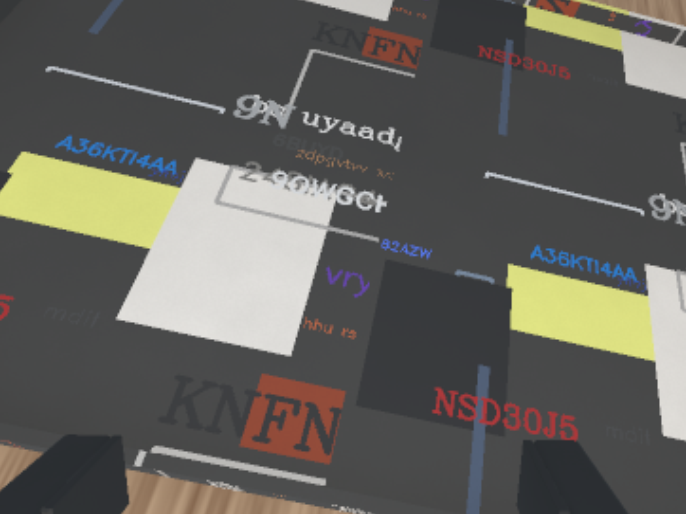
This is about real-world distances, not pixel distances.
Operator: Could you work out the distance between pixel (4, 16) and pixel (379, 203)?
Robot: 157 millimeters
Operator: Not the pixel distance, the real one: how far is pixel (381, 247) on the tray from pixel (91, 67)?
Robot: 126 millimeters
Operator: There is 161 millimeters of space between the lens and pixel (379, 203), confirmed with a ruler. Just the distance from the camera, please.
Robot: 161 millimeters
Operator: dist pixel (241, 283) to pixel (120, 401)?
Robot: 41 millimeters
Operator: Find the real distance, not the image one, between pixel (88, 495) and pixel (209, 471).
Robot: 33 millimeters
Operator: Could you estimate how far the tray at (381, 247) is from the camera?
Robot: 152 millimeters
